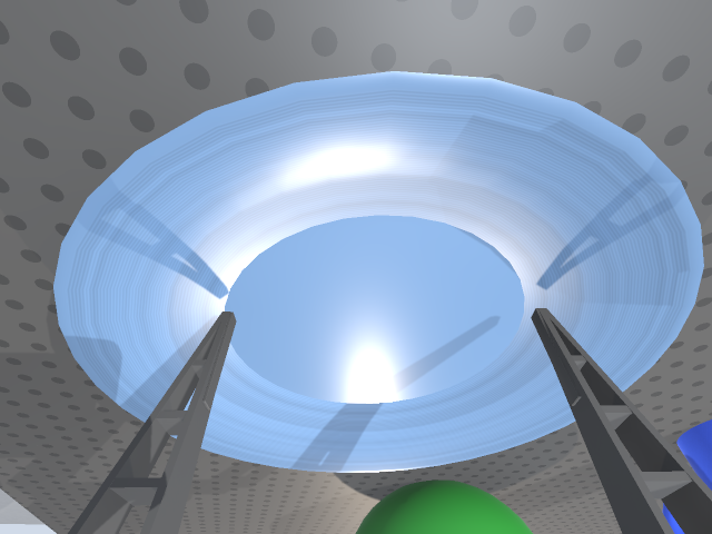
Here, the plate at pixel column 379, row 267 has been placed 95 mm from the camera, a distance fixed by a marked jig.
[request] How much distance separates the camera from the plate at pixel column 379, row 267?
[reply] 95 mm
